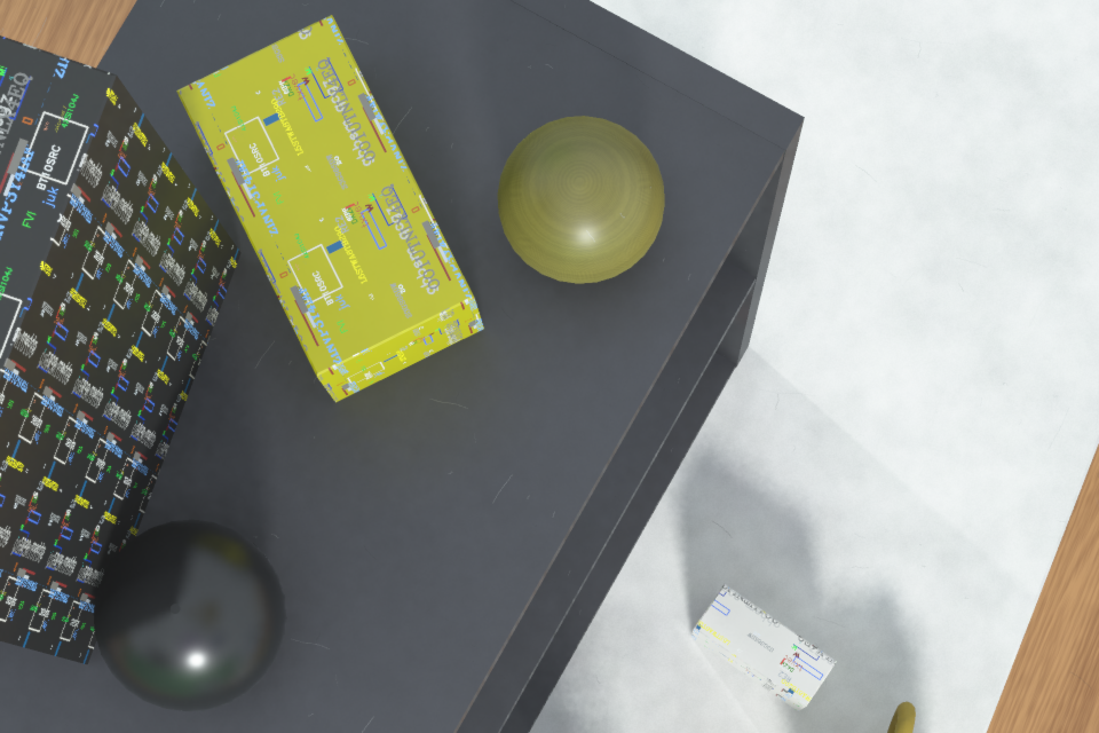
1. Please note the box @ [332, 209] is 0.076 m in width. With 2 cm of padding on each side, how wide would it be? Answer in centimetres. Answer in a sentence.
Going by the figure you gave, it's 11.6 cm.
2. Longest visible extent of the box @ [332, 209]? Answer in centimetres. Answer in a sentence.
The true length of the box @ [332, 209], not its pixel size, is 16 cm.
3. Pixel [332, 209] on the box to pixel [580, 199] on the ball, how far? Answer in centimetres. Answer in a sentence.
As the crow flies, pixel [332, 209] on the box to pixel [580, 199] on the ball is 11 cm.
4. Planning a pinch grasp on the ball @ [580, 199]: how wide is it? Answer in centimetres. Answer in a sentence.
The true width of the ball @ [580, 199] is 7.5 cm.
